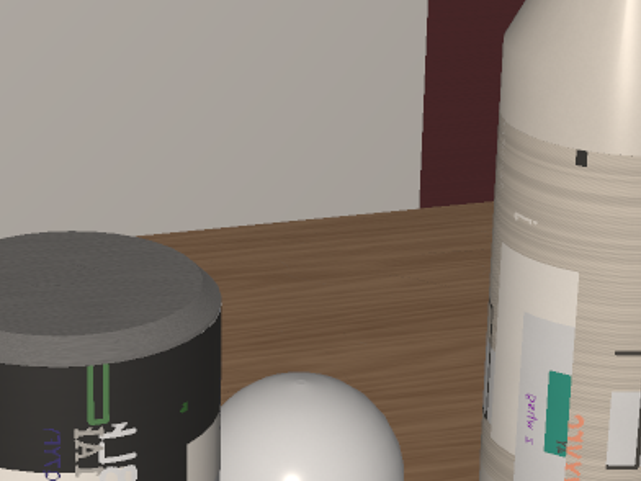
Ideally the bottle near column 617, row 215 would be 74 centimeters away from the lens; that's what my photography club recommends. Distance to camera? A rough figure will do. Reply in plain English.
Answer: 55 centimeters or so.
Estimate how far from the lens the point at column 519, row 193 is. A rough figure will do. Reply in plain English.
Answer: 57 centimeters.
